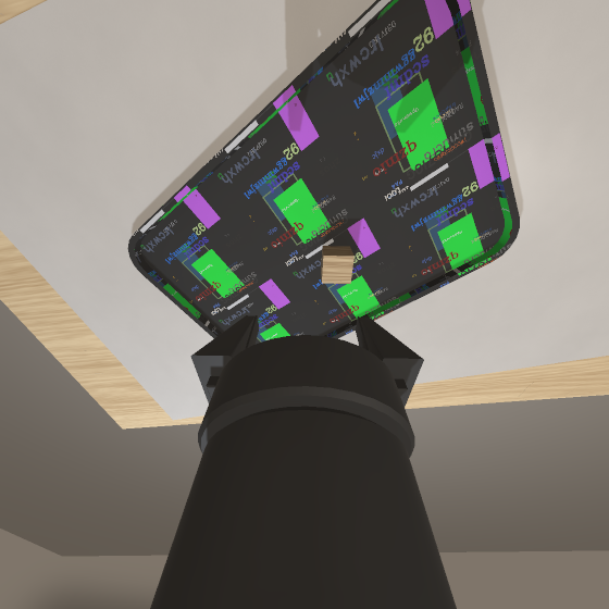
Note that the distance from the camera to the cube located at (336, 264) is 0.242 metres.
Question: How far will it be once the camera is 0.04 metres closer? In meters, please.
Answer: 0.202 metres

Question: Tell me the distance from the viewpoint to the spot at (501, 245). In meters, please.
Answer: roughly 0.25 metres

